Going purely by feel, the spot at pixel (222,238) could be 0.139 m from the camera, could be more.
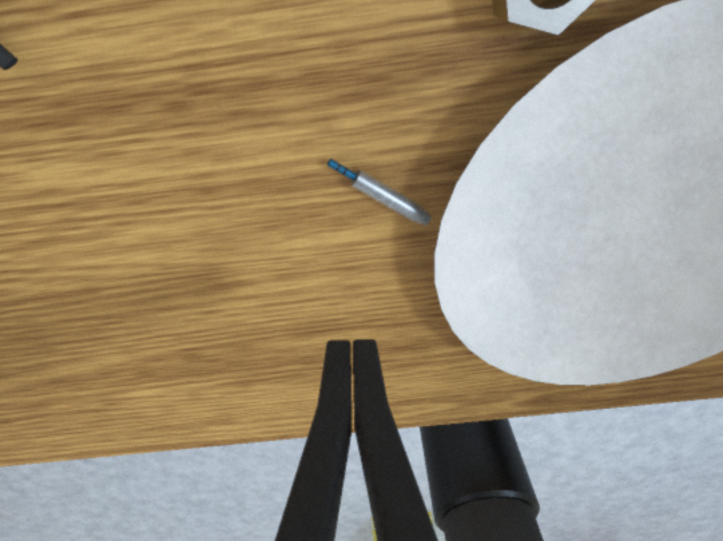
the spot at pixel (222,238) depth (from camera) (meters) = 0.201
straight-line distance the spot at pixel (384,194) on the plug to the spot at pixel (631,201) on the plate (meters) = 0.118
